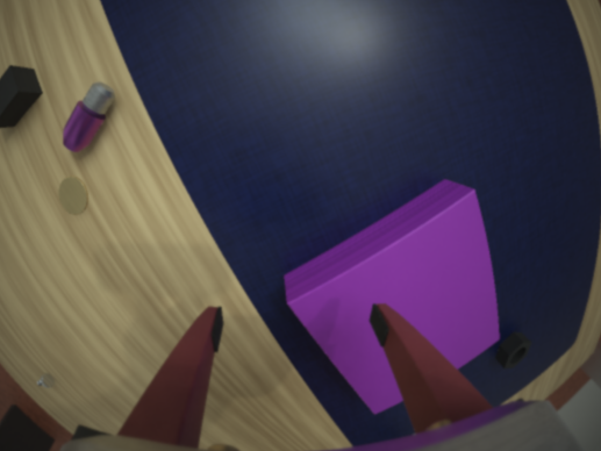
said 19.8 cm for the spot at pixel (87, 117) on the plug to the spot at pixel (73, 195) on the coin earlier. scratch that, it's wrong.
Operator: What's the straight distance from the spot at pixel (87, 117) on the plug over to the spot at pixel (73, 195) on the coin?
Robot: 5.1 cm
